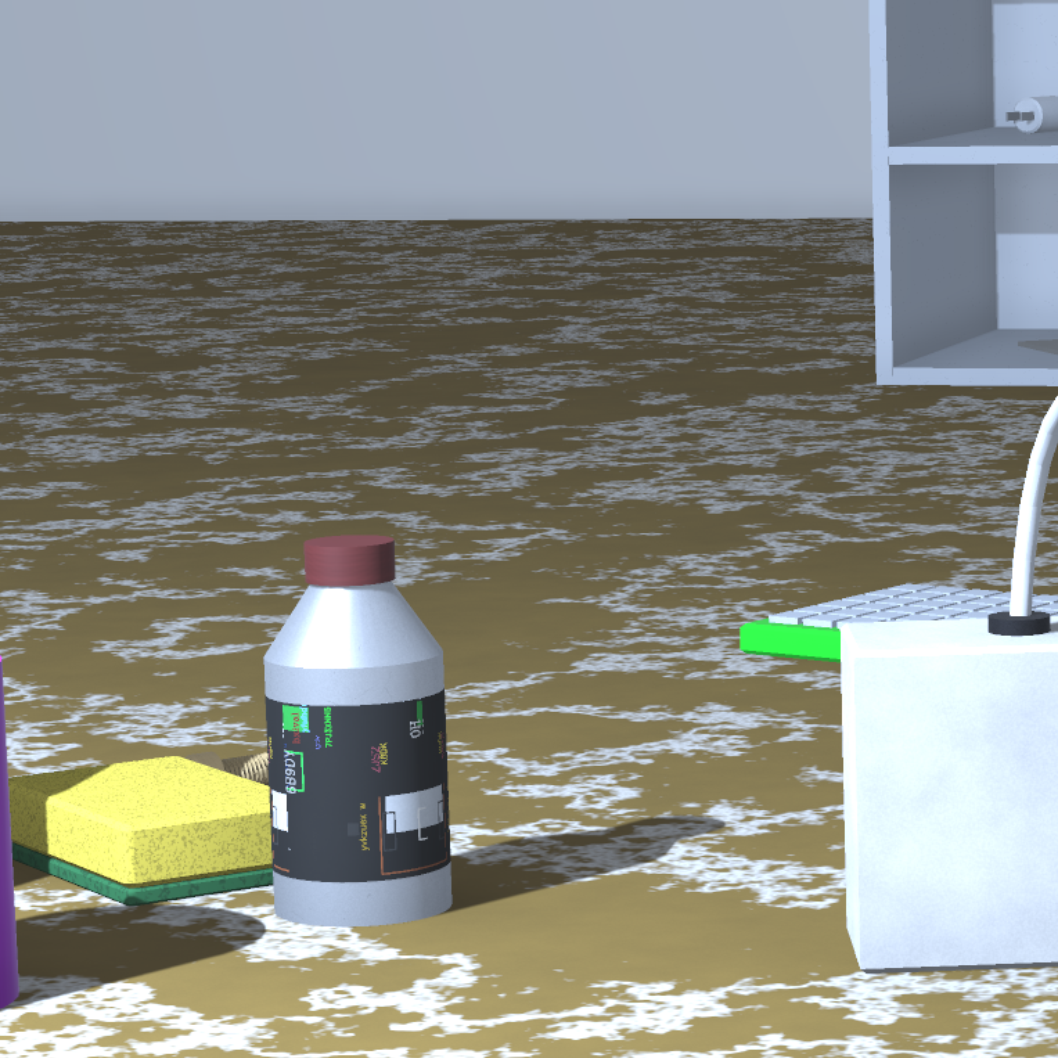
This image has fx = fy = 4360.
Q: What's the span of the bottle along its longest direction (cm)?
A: 13 cm
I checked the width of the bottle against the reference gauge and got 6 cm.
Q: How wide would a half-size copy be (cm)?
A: 3 cm
